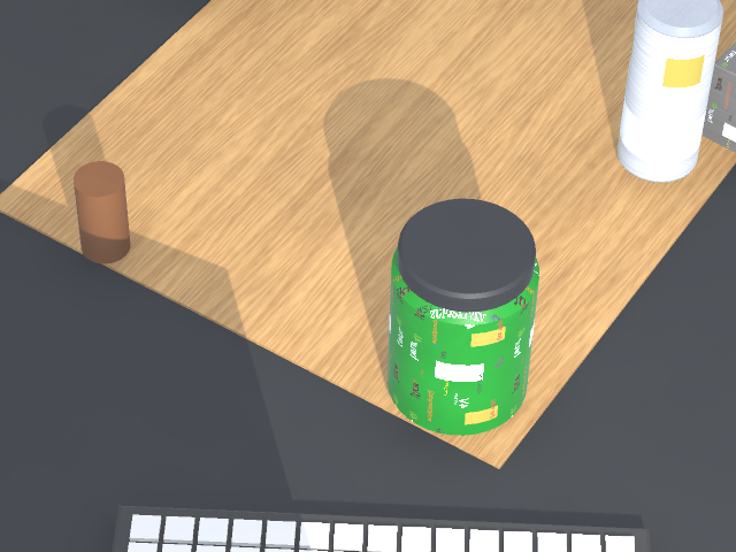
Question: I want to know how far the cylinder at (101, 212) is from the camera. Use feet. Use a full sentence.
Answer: The camera sees the cylinder at (101, 212) at a depth of 4.4 feet.

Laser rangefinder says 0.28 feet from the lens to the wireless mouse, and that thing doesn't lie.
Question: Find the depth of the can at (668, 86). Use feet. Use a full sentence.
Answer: The range from the camera to the can at (668, 86) is 4.5 feet.

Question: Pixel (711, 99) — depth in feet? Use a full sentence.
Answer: Along the camera's viewing axis, pixel (711, 99) is 4.7 feet out.

